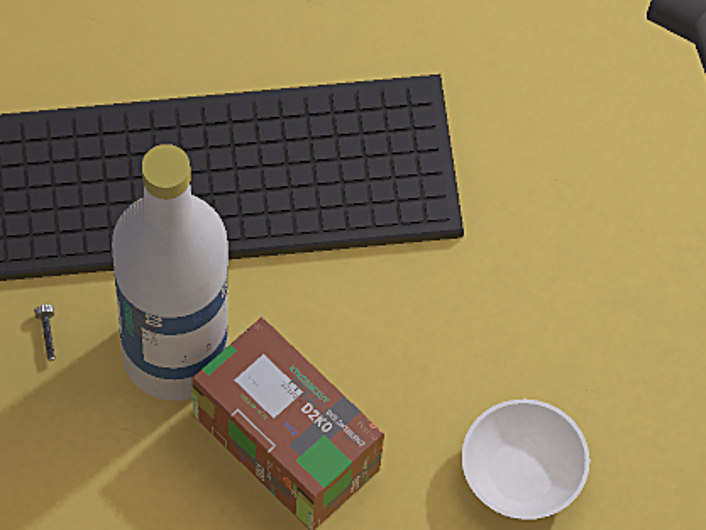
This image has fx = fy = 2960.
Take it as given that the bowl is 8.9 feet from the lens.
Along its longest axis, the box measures 0.6 feet.
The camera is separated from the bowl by 8.9 feet.
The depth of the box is 8.6 feet.
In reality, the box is 0.4 feet wide.
